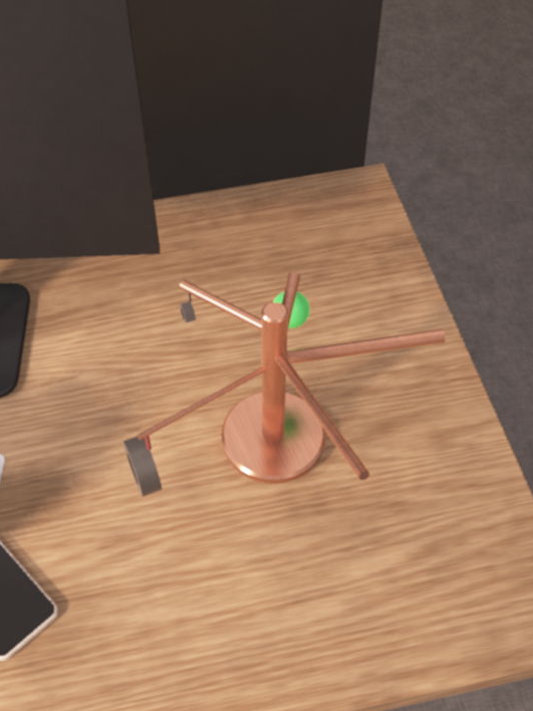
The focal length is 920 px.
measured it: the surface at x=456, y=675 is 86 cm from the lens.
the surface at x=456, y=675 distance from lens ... 86 cm
